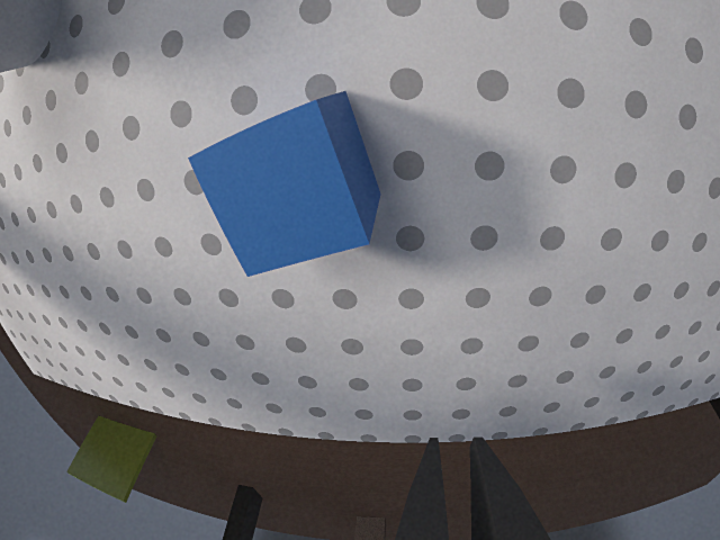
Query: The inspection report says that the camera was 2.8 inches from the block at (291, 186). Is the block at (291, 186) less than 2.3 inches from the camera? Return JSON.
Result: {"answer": false}
